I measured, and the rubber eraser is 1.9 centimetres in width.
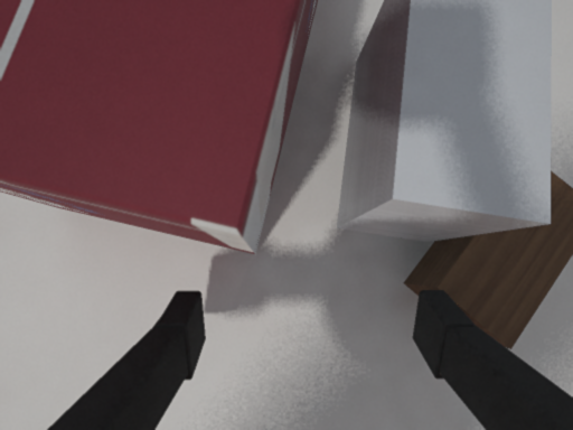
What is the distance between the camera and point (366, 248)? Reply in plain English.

The distance from the camera to point (366, 248) is 14.6 centimetres.

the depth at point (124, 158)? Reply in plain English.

The range from the camera to point (124, 158) is 5.2 centimetres.

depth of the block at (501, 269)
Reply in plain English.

The distance between the lens and the block at (501, 269) is 11.8 centimetres.

